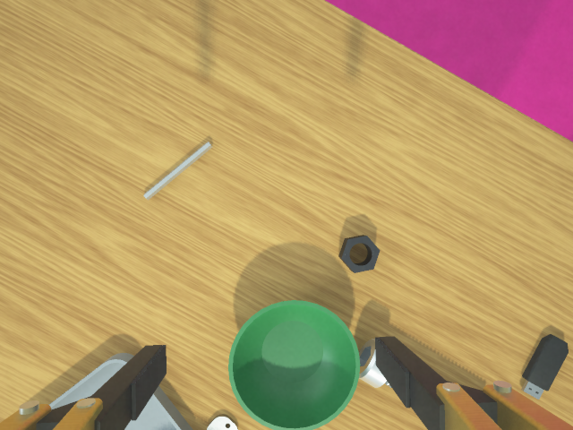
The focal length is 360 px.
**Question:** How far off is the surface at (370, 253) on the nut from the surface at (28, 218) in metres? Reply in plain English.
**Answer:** My estimate is 0.263 m.

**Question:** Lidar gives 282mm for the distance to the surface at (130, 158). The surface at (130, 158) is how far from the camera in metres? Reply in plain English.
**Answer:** That's given as 0.282 m.

